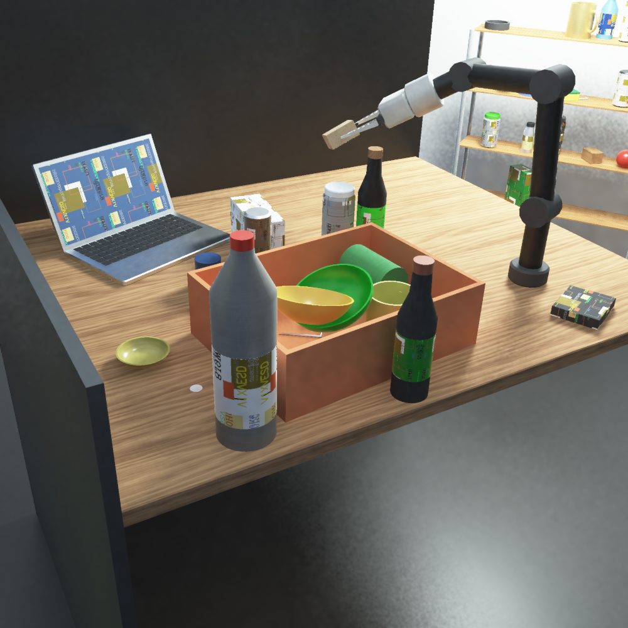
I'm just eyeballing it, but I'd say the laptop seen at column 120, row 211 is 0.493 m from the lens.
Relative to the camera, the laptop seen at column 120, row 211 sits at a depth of 1.652 m.
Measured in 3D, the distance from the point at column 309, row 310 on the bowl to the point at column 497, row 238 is 0.736 m.
